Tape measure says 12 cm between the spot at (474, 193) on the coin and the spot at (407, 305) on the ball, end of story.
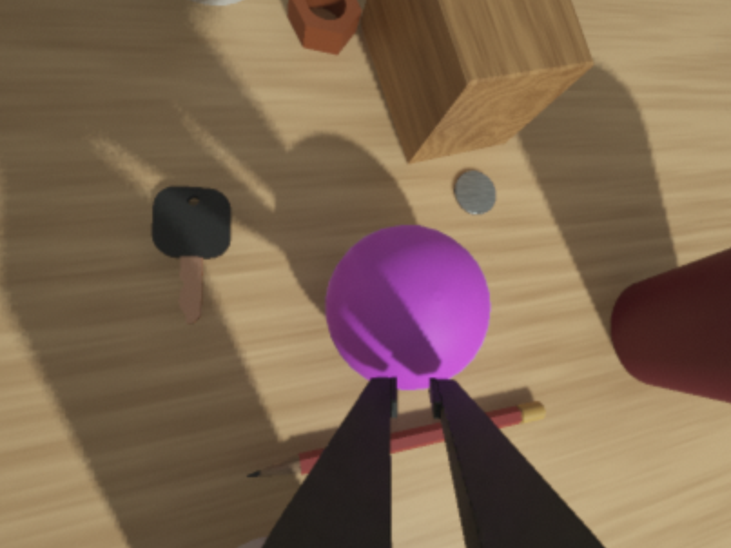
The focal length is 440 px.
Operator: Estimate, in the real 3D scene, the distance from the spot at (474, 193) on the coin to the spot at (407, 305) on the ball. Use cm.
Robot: 12 cm
